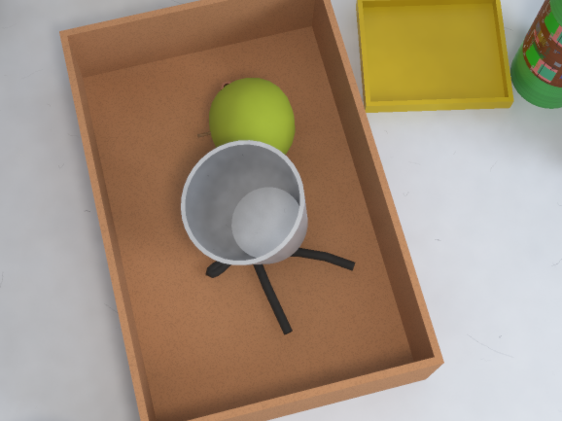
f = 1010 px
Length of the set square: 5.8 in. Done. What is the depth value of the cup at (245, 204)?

29.7 in

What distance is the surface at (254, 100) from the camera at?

28.5 in

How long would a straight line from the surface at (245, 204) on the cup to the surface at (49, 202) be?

6 in

